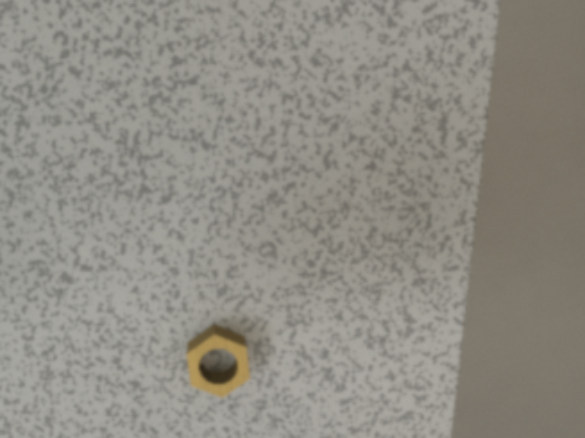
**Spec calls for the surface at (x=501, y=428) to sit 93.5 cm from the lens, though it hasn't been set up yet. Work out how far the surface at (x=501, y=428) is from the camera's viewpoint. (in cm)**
The camera sees the surface at (x=501, y=428) at a depth of 28.2 cm.

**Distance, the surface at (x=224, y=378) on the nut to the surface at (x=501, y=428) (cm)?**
The vector from the surface at (x=224, y=378) on the nut to the surface at (x=501, y=428) has a length of 9.9 cm.

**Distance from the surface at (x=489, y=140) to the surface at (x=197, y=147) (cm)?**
The Euclidean distance from the surface at (x=197, y=147) to the surface at (x=489, y=140) measures 9 cm.

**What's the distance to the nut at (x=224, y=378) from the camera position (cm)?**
The camera sees the nut at (x=224, y=378) at a depth of 26.1 cm.

